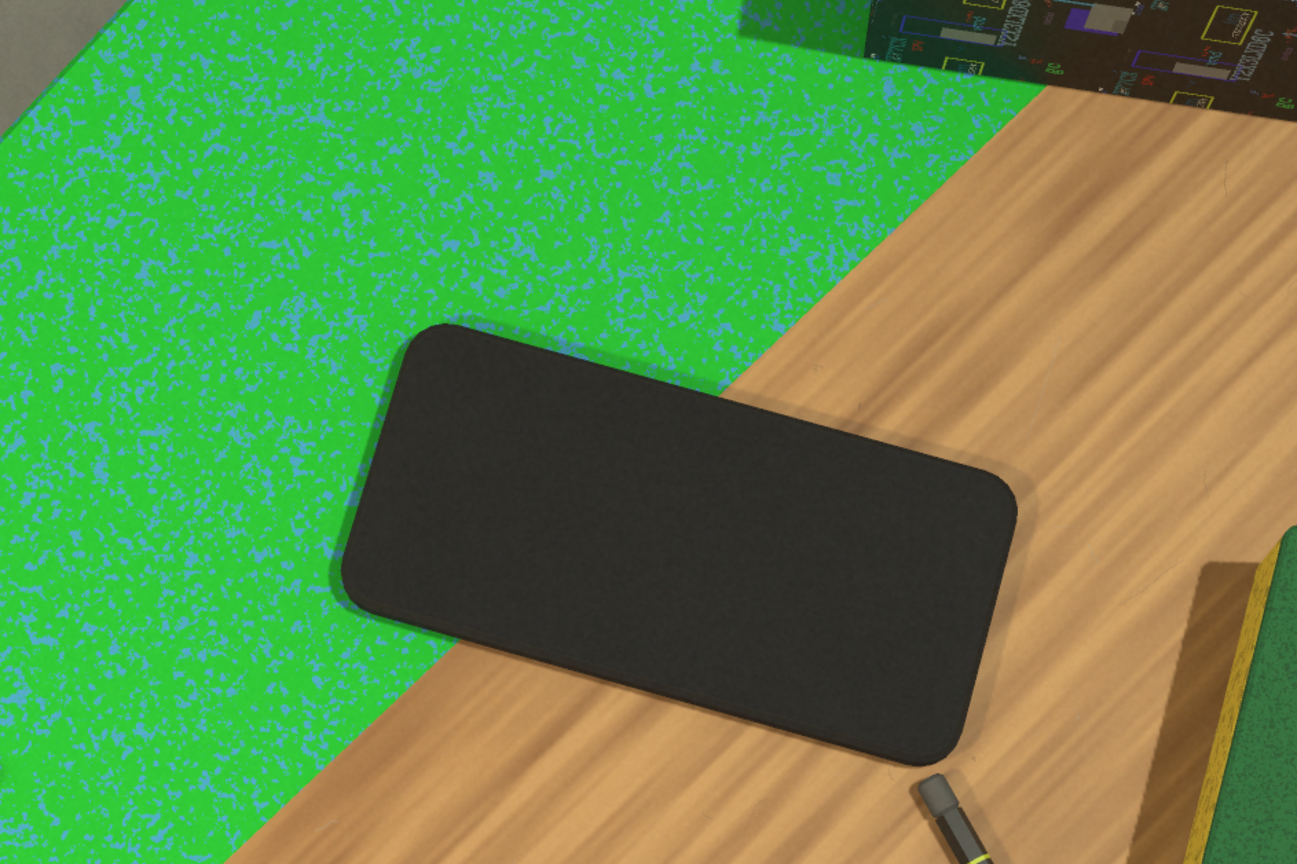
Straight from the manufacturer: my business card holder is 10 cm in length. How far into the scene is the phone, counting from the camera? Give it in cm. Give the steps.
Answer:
Physical size ~ 15.3 cm
Edges: (372, 458), (987, 629)
Size in pixels = sqrt((987 - 372)**2 + (629 - 458)**2) = 638 px
Focal length ~ 3930 px
Depth = focal length * physical size / size in pixels = 3930 * 15.3 / 638 = 94.2 cm
